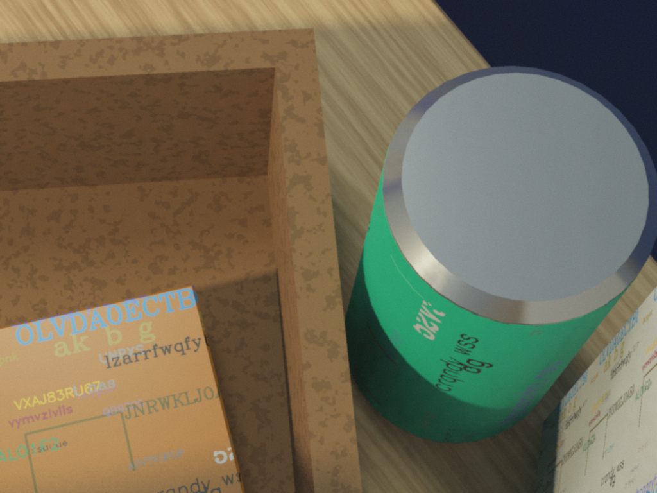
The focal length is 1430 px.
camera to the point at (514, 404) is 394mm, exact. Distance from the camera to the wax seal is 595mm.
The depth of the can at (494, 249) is 324mm.
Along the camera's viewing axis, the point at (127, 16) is 479mm out.
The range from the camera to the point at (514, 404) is 394mm.
